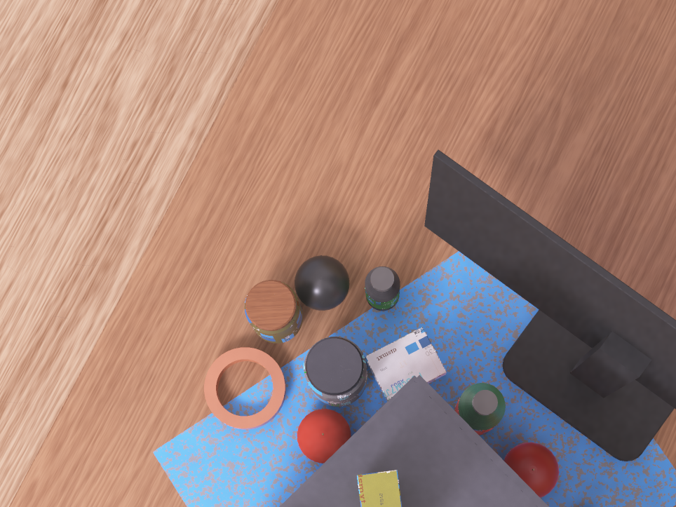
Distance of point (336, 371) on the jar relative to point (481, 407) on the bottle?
0.2 meters
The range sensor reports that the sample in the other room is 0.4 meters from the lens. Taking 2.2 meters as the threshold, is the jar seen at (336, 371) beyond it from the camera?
No
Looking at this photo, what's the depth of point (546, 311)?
1.8 meters
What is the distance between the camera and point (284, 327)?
1.8 meters
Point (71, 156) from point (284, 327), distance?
1 meter
